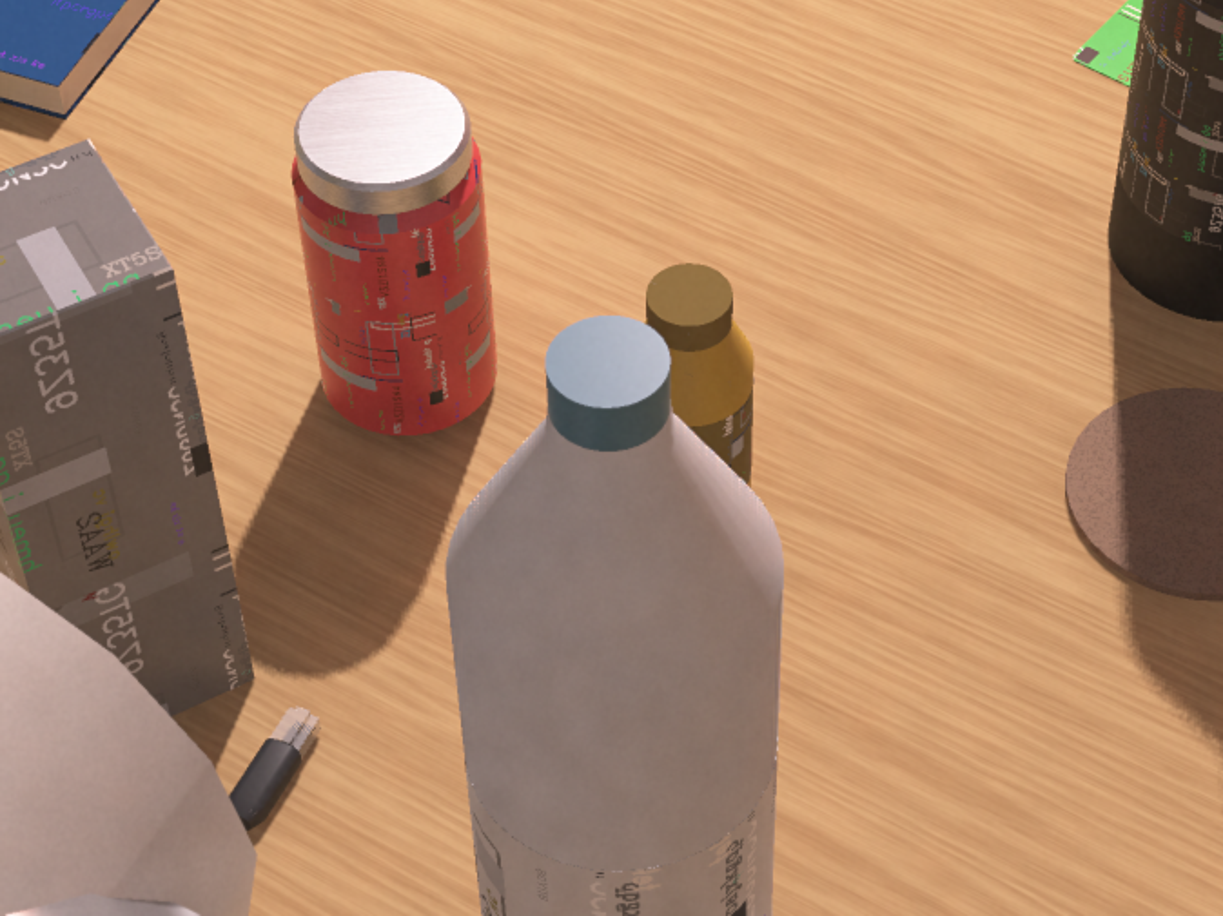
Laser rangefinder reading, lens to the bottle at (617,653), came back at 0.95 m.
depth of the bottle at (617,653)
0.95 m.
